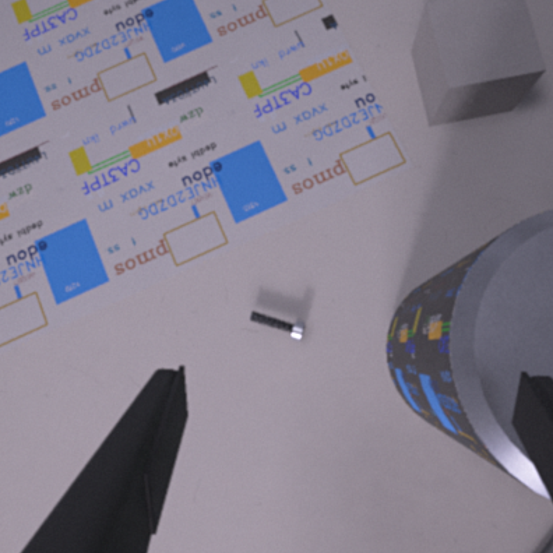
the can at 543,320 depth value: 118 mm
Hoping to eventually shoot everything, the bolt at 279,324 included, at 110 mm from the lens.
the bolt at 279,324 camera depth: 238 mm
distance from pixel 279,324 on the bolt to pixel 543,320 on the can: 132 mm
